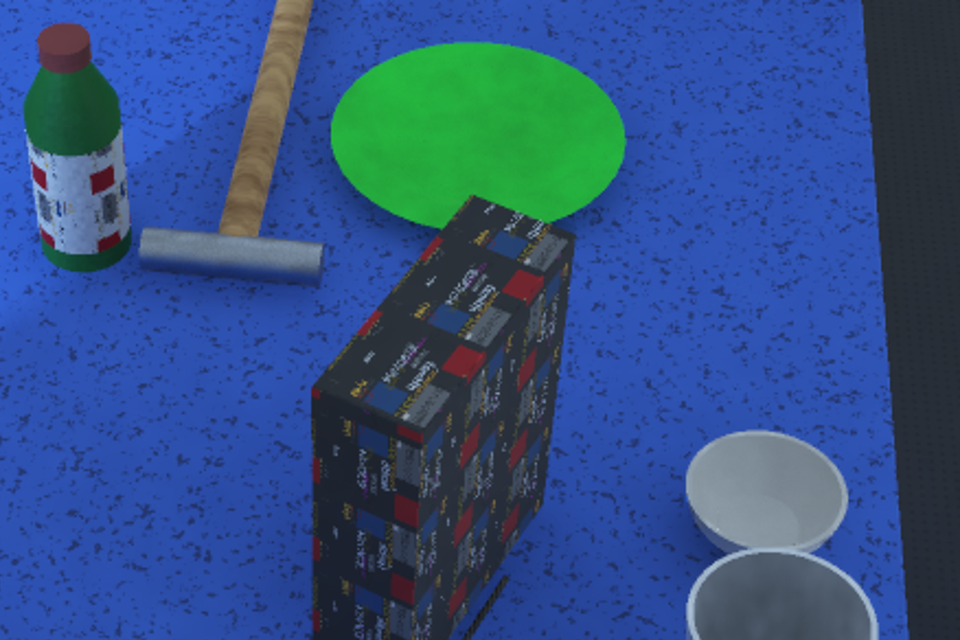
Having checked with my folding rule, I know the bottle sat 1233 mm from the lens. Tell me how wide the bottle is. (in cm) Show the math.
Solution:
Distance from the camera = 123.3 cm (as stated)
Edges: (28, 153), (122, 141)
Apparent size = sqrt((122 - 28)^2 + (153 - 141)^2) = 95 px
Focal length: about 2120 px
Physical size = distance from the camera * apparent size / focal length = 123.3 * 95 / 2120 = 5.5 cm
